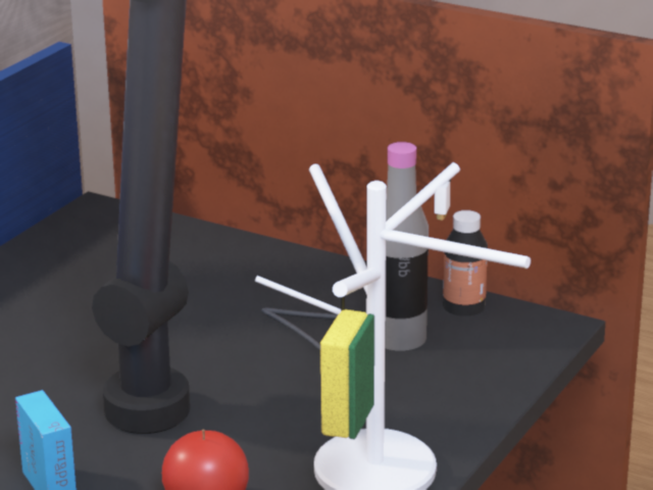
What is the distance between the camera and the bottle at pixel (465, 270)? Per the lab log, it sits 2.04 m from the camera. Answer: The z-distance from the camera to the bottle at pixel (465, 270) is 2.04 m.
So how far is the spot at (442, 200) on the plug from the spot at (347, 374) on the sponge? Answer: The vector from the spot at (442, 200) on the plug to the spot at (347, 374) on the sponge has a length of 0.23 m.
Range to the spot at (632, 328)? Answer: Relative to the camera, the spot at (632, 328) sits at a depth of 2.13 m.
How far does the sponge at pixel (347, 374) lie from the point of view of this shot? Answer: The distance from the camera to the sponge at pixel (347, 374) is 1.54 m.
